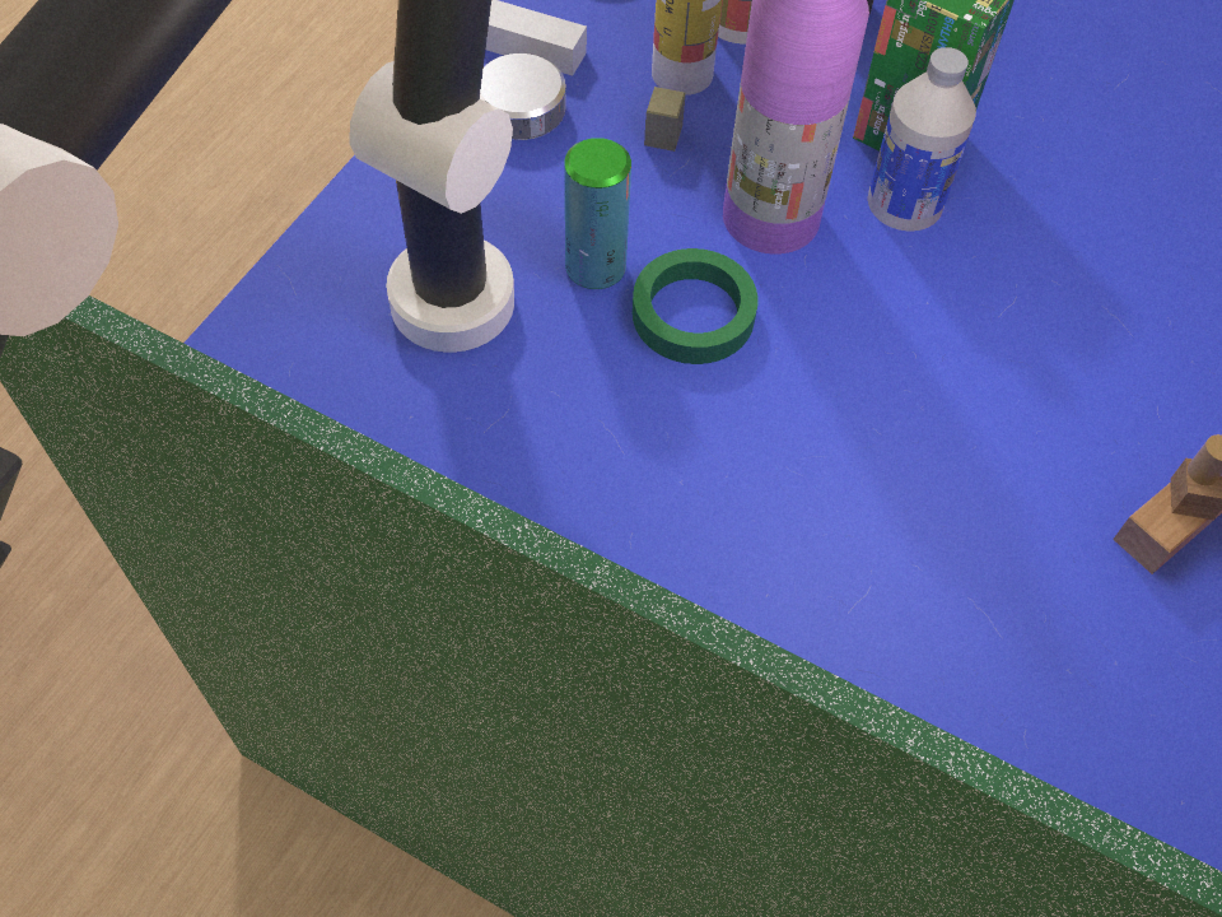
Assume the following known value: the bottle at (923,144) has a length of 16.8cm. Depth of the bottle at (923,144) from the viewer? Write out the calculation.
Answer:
Physical span = 16.8 cm (your figure)
Edges: (894, 227), (954, 49)
Span in the image = √((954 - 894)² + (227 - 49)²) = 188 px
Focal length ≈ 1330 px
Depth = focal length × physical span / span in the image = 1330 × 16.8 / 188 = 118.9 cm
